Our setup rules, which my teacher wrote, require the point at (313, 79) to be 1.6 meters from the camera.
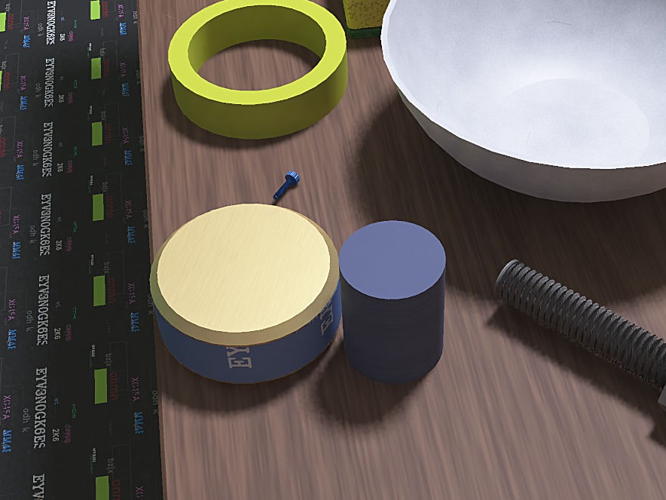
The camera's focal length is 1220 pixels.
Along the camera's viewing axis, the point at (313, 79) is 0.643 meters out.
